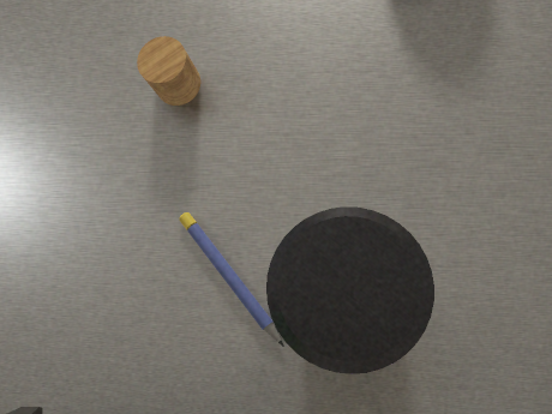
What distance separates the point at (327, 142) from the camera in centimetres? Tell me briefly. Roughly 32.5 centimeters from the viewpoint.
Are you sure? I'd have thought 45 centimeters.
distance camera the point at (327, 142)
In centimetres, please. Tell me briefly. Looks like 32.5 centimeters.
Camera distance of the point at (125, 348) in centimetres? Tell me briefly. Close to 31.4 centimeters.
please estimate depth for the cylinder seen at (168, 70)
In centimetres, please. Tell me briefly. Approximately 31.3 centimeters.
